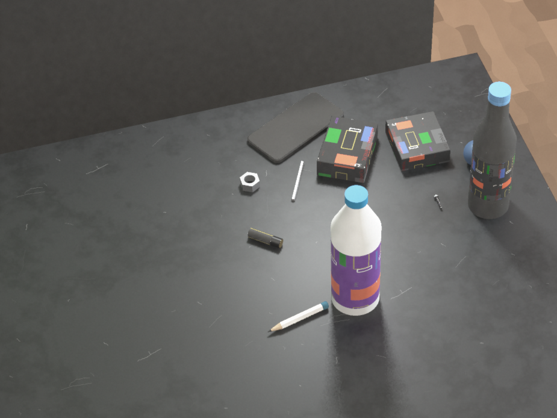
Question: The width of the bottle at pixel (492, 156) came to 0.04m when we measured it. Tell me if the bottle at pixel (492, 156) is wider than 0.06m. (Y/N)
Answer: N.

